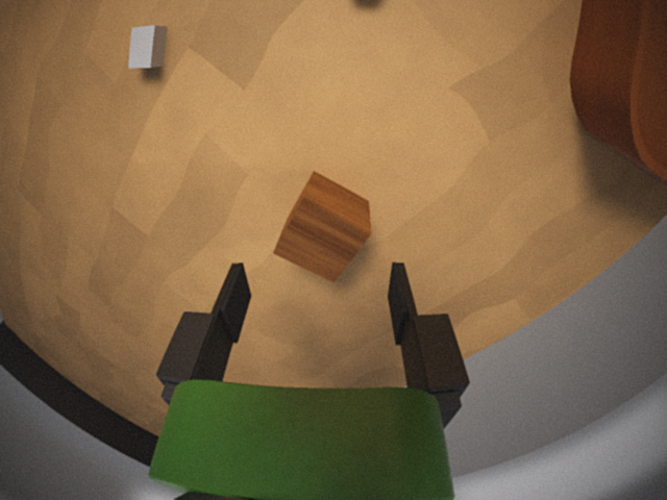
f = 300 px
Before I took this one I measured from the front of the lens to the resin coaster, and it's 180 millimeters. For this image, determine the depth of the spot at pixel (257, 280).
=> 234 millimeters
